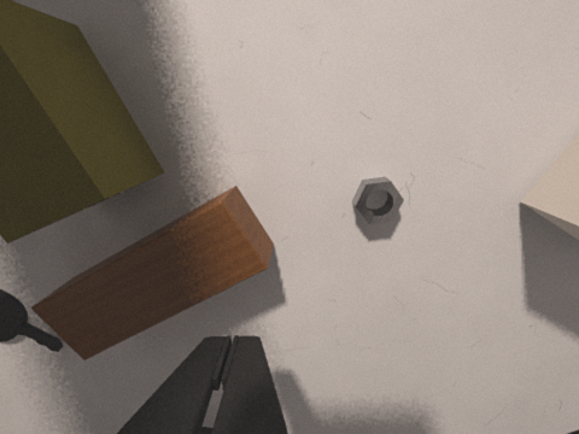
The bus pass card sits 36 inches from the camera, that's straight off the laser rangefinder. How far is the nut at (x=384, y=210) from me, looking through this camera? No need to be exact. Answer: 5 inches
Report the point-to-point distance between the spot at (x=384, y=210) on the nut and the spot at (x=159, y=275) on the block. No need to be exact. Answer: 3 inches
